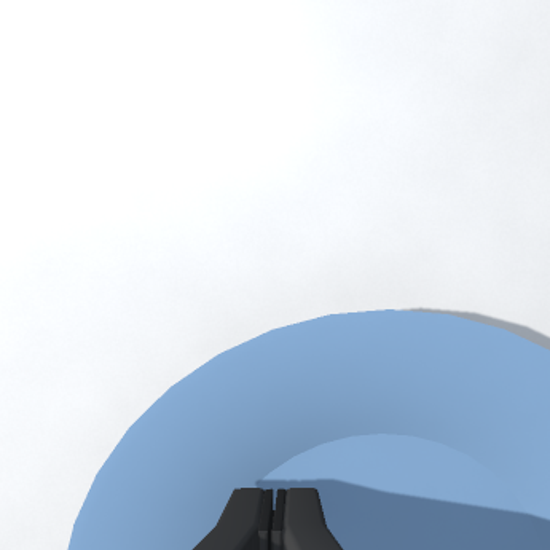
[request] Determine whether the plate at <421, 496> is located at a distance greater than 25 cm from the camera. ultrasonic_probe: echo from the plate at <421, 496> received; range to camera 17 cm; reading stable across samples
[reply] No
